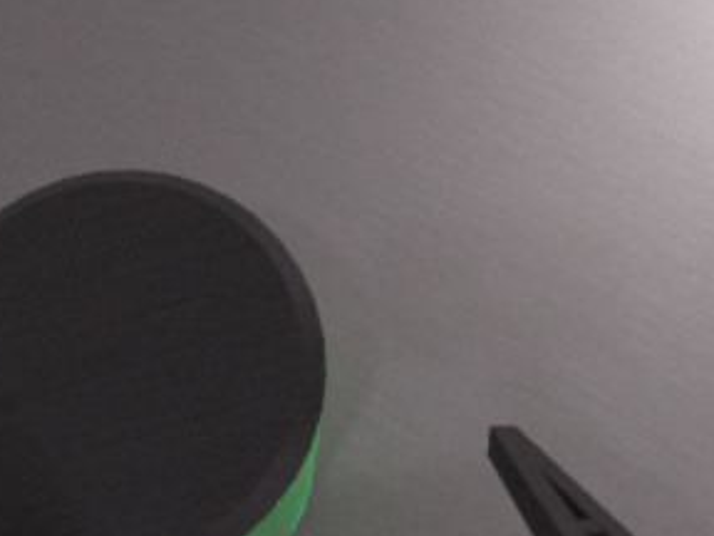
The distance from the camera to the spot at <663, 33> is 13.4 inches.
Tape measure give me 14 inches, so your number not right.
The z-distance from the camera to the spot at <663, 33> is 14 inches.
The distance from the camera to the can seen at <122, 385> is 7.7 inches.
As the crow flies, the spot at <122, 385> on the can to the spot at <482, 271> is 6.1 inches.
